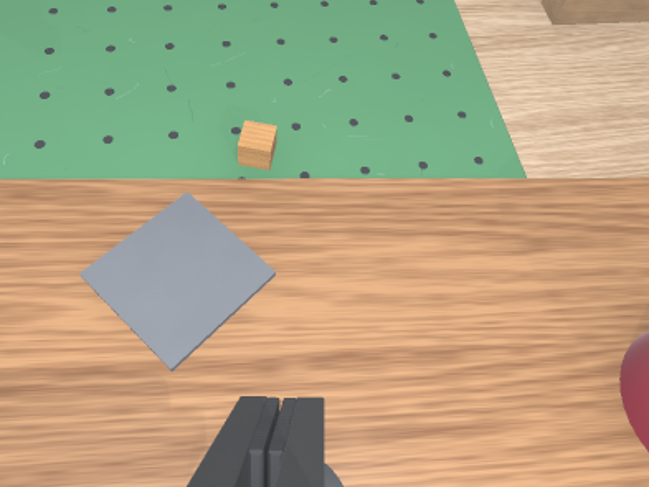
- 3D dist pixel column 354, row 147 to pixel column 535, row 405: 0.19 m
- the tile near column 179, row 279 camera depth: 0.33 m
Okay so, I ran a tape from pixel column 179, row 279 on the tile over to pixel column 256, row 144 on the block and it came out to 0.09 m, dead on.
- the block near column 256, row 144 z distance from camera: 0.34 m
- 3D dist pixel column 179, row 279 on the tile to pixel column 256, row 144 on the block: 0.09 m
